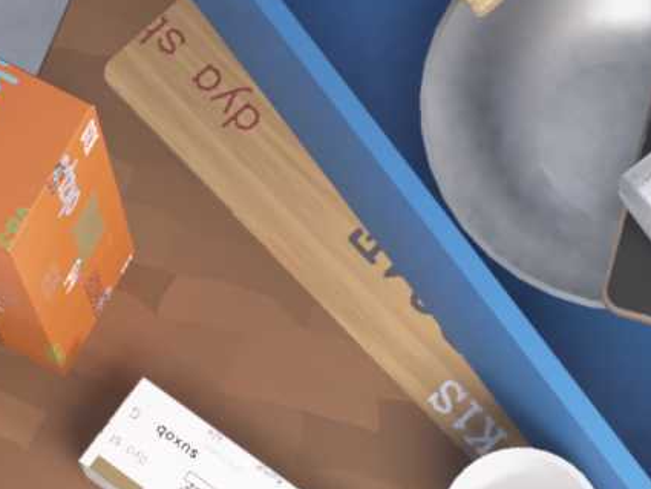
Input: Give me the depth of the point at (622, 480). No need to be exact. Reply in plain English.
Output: Roughly 107 cm from the viewpoint.
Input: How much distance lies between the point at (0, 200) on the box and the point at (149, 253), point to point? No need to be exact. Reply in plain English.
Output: Around 22 cm.
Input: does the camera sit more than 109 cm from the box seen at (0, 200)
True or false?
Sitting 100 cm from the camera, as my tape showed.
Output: False
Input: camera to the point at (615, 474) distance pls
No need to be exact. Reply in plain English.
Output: The camera is 106 cm from the point at (615, 474).
